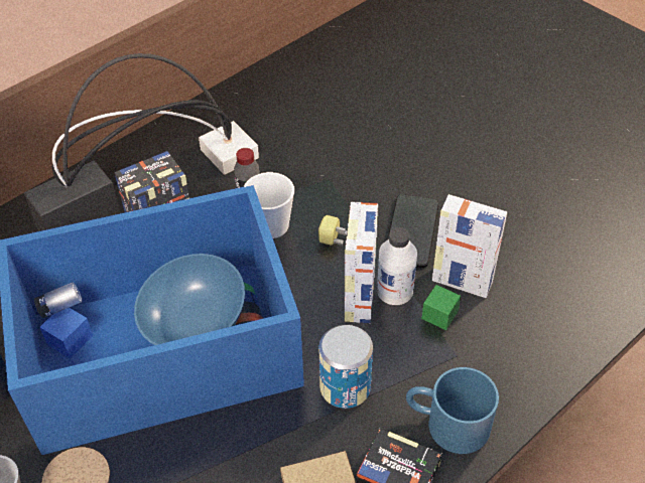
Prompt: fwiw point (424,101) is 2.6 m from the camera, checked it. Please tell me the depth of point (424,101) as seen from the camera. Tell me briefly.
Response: Point (424,101) is at a depth of 2.6 m.

